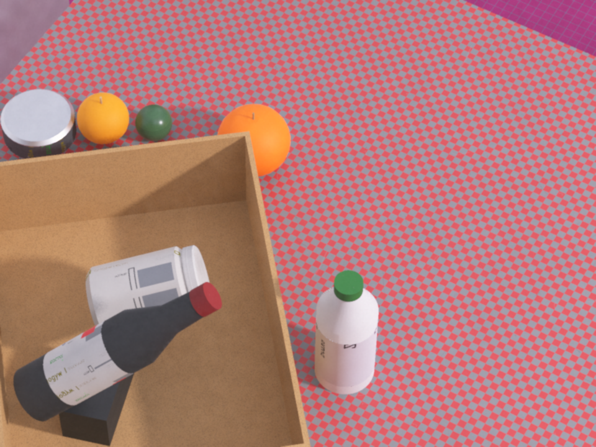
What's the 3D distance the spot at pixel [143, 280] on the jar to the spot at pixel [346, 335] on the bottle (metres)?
0.21
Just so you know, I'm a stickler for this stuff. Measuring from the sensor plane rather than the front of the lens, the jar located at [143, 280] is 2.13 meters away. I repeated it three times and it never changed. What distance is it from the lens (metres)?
2.13
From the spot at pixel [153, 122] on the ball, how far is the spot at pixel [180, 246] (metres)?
0.16
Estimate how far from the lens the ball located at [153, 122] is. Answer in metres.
2.38
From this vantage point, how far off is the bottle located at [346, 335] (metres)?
2.12
